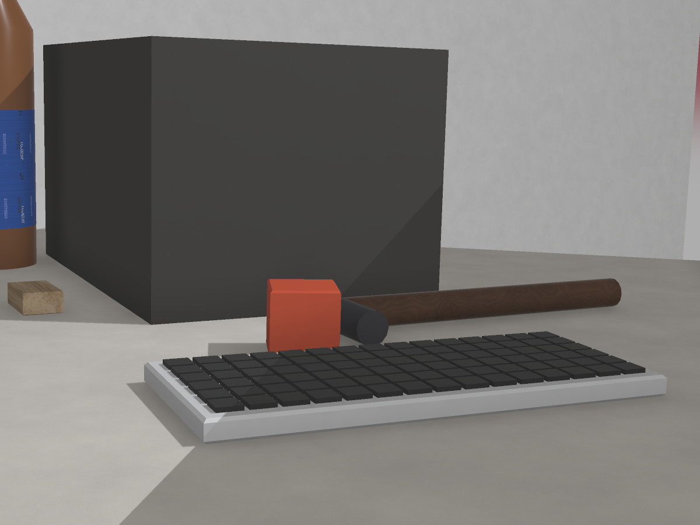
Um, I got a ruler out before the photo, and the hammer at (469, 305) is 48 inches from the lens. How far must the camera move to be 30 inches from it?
18 inches
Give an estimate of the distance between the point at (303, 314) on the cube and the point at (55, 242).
25.4 inches
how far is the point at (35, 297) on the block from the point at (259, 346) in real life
10.8 inches
